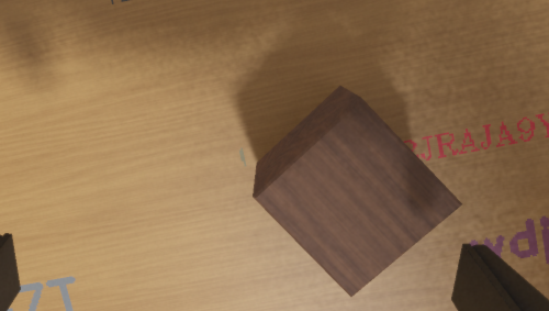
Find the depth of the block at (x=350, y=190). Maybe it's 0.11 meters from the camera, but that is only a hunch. Roughly 0.135 meters from the viewpoint.
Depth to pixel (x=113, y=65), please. Close to 0.166 meters.
